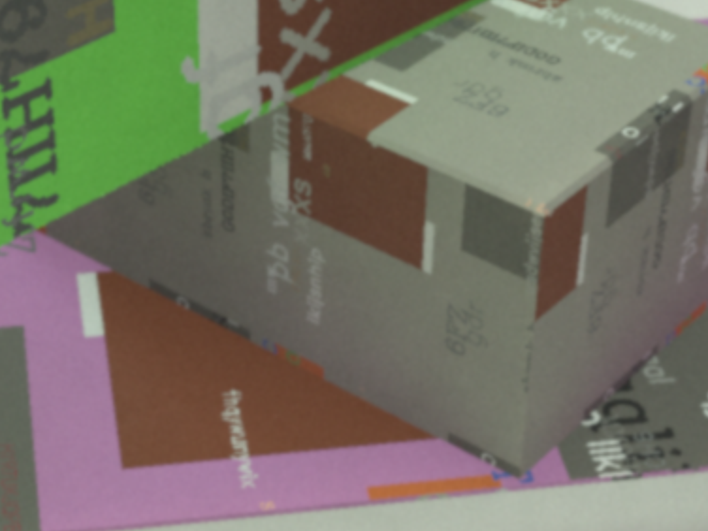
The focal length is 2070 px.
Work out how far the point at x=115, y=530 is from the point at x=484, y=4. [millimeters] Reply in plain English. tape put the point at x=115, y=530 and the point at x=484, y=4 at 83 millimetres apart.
Using the given value, 83 millimetres.
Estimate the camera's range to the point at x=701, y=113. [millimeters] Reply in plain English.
The camera is 256 millimetres from the point at x=701, y=113.
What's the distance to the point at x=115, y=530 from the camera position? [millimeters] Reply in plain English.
That's 247 millimetres.
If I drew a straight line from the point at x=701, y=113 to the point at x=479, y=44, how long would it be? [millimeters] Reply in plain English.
Straight line: 29 millimetres.
